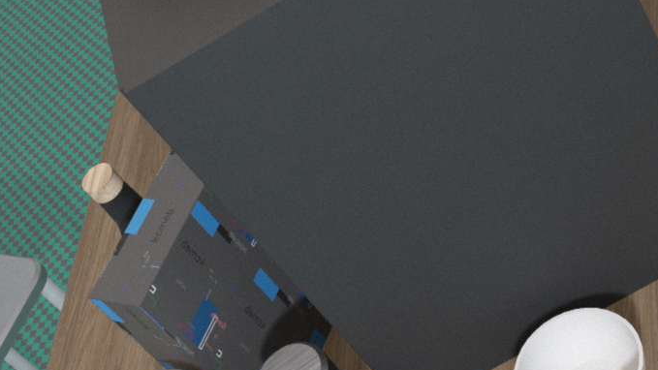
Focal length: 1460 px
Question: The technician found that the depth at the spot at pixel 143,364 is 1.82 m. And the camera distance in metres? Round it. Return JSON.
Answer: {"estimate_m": 1.82}

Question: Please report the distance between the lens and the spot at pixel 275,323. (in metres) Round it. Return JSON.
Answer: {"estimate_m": 1.62}

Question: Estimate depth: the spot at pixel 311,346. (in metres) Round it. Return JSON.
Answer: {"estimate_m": 1.49}

